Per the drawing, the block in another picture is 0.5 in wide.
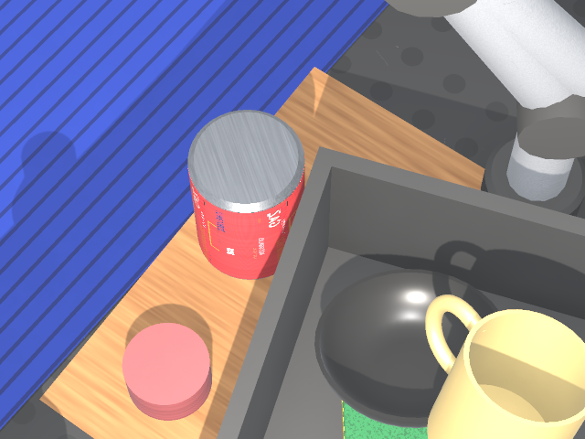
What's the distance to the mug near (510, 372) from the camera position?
Roughly 35.1 in from the viewpoint.
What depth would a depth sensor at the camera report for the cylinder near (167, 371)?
Maybe 37.9 in.
